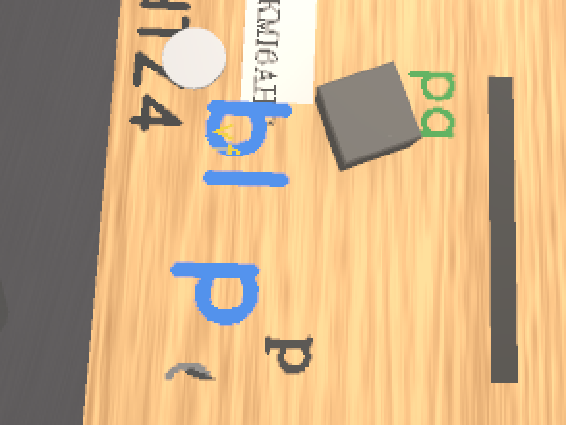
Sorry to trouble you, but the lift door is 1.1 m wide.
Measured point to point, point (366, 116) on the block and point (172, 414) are 0.111 m apart.
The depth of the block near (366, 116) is 0.195 m.
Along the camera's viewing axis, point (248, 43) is 0.222 m out.
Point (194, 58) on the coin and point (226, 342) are 0.094 m apart.
